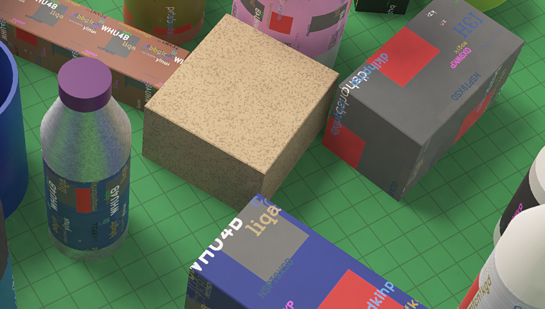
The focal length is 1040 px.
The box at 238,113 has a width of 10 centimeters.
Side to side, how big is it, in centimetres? 10 centimetres
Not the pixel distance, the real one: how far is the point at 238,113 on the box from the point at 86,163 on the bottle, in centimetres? 12.3 centimetres
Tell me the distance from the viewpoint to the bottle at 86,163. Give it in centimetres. 53.5 centimetres
